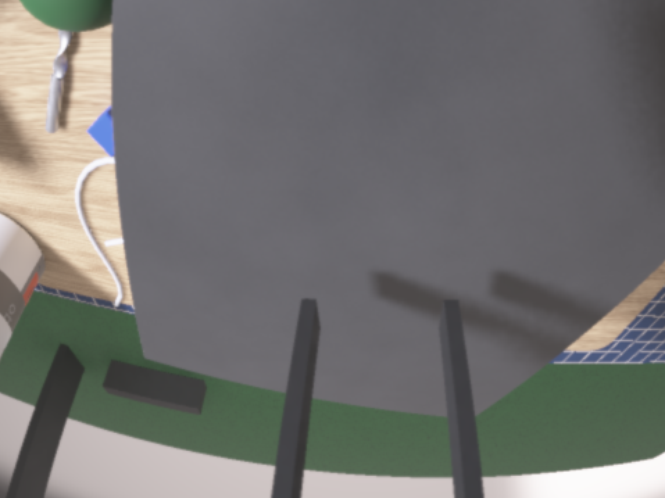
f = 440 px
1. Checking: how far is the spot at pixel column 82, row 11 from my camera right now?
4.3 inches
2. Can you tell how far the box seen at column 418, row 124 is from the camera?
3.7 inches
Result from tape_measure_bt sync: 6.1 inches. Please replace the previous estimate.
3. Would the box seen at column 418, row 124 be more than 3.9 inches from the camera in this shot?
yes
